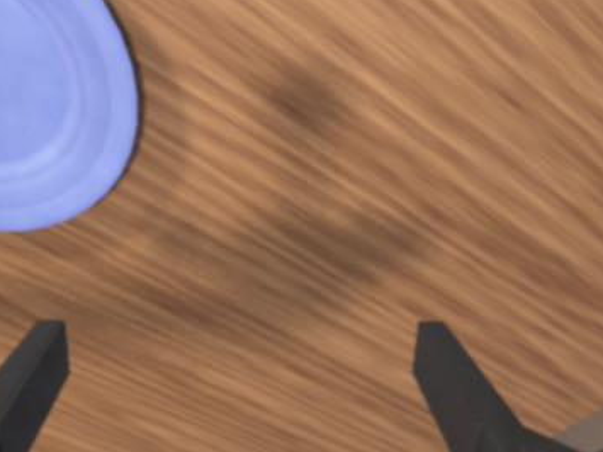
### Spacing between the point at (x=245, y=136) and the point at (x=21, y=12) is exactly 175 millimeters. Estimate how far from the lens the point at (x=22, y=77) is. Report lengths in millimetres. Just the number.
344

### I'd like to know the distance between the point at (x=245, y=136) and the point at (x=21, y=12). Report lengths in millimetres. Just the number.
175

